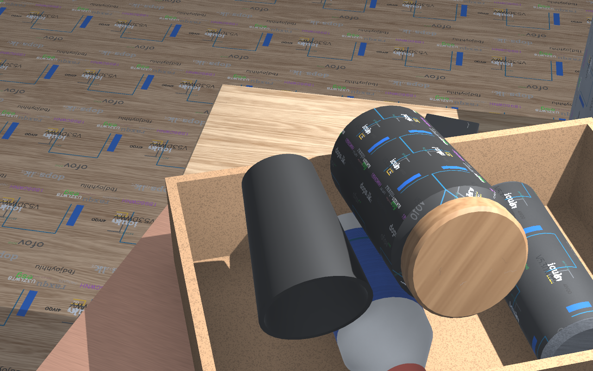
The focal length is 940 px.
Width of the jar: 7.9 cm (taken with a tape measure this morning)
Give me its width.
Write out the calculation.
Real size ≈ 7.9 cm (given)
Answer: 7.9 cm
